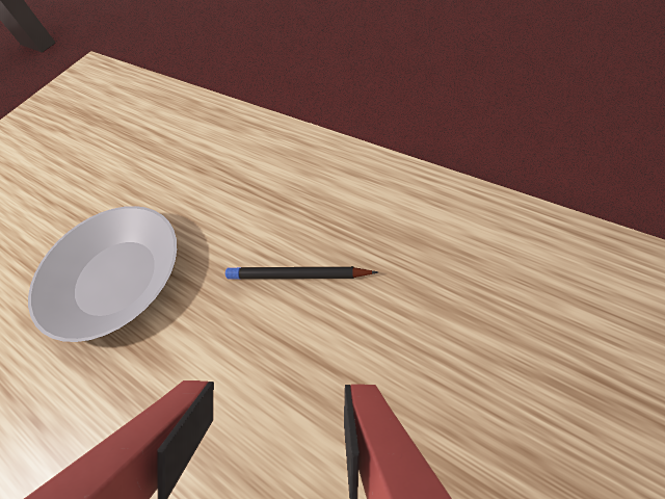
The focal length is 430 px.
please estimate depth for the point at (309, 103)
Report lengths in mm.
2010
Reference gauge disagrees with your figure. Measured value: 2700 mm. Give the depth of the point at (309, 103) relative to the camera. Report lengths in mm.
2700
